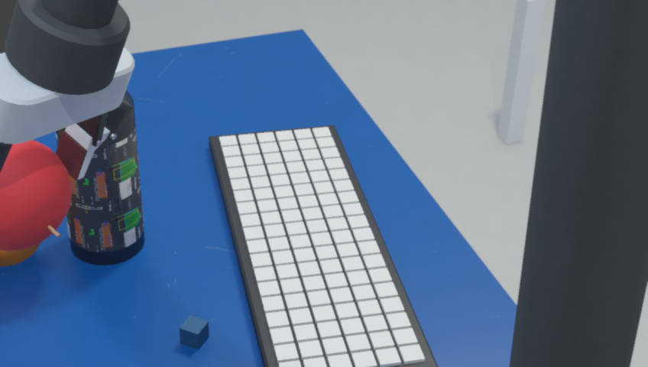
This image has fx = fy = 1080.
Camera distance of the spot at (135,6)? Approx. 317.3 cm.
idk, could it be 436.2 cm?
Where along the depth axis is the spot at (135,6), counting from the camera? Approx. 317.3 cm.
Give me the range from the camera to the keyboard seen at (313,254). Approx. 92.9 cm.
